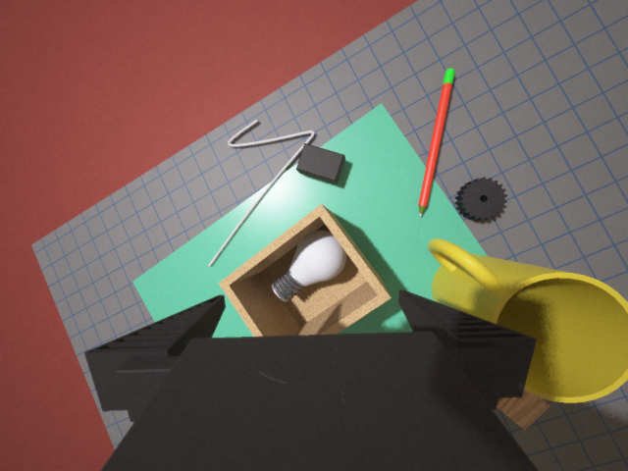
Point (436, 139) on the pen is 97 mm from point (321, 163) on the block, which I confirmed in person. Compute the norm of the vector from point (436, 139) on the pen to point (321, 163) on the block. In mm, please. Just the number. 97
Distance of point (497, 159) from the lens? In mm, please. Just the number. 202
